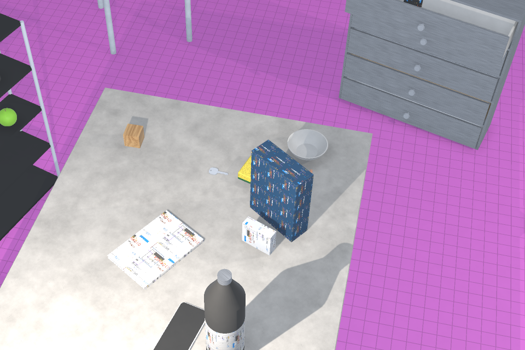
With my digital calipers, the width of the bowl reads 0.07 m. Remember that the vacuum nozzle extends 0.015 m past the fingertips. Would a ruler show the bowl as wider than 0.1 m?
no

